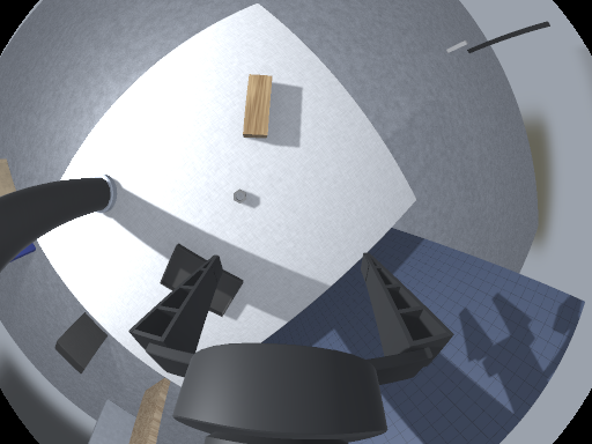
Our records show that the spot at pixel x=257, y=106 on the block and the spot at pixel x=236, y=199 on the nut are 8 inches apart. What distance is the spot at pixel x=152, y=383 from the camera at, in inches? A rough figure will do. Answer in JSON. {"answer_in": 51}
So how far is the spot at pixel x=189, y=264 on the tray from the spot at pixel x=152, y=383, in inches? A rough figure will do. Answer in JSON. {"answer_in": 82}
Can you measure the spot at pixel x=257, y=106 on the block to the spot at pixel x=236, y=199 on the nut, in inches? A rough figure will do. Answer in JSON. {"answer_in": 8}
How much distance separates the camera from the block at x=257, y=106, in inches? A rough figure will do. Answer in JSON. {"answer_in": 15}
